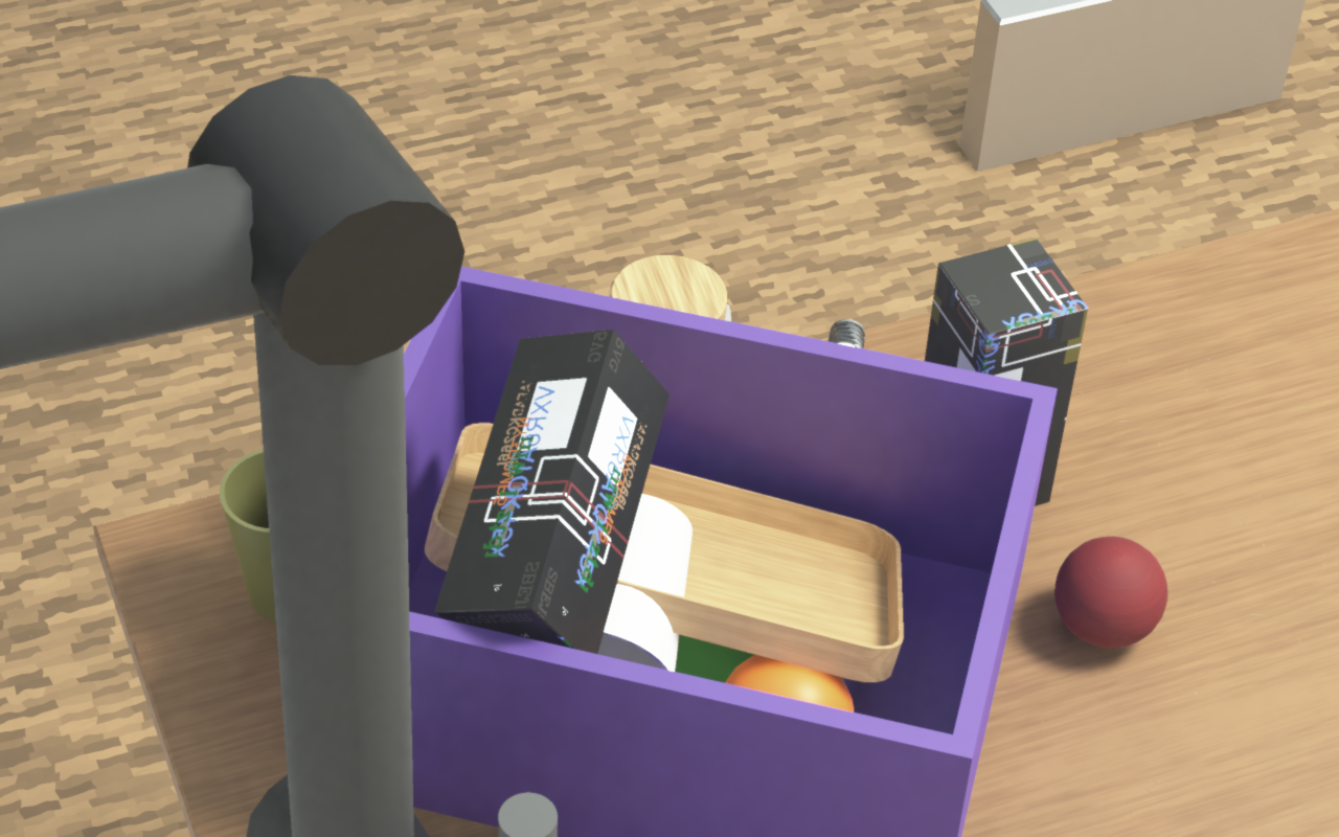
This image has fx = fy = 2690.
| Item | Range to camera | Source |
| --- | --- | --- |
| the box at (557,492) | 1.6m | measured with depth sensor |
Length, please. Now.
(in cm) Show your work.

Distance = 160.0 cm (your figure)
Edge pixels: (515, 635), (599, 331)
Size in the image = sqrt((599 - 515)^2 + (635 - 331)^2) = 315 px
Real size = distance * size in the image / focal length = 160.0 * 315 / 2690 = 18.7 cm
